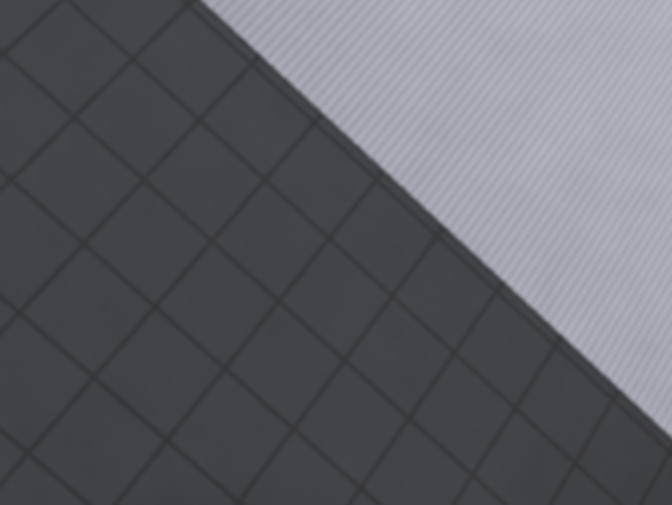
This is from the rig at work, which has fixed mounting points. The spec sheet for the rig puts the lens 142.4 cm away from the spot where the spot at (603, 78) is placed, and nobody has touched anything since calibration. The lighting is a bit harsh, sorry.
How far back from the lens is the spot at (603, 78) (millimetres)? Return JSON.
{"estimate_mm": 1424}
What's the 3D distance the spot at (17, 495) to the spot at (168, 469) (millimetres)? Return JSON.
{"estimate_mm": 22}
